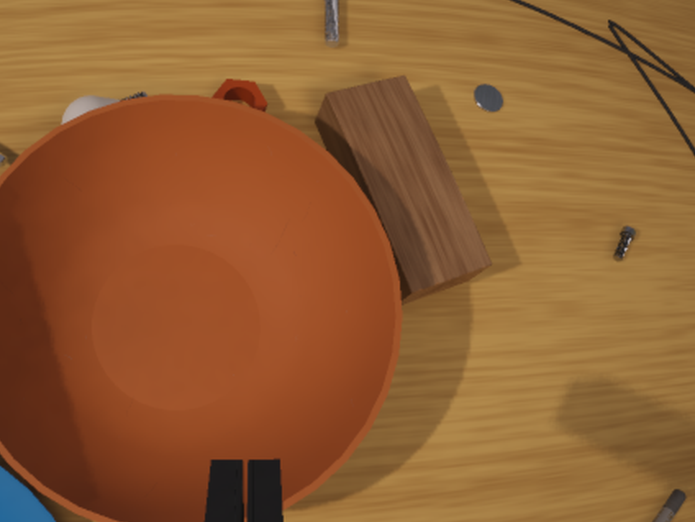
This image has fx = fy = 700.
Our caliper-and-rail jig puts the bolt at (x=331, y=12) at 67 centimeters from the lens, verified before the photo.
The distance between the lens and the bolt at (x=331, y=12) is 67 centimeters.
